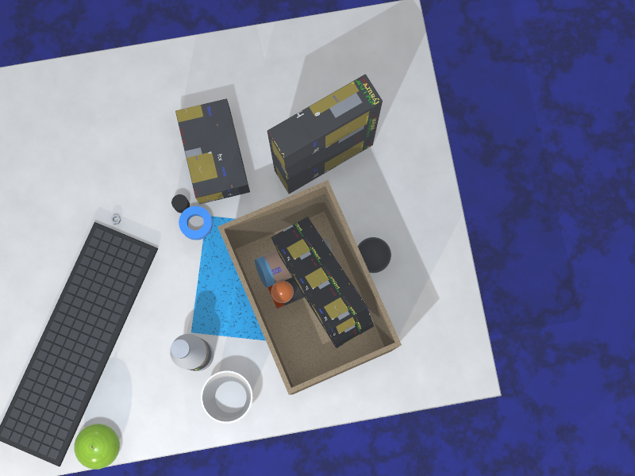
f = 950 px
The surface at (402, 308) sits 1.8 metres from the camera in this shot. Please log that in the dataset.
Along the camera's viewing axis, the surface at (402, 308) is 1.8 metres out.
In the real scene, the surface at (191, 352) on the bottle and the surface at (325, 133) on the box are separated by 0.4 metres, point to point.
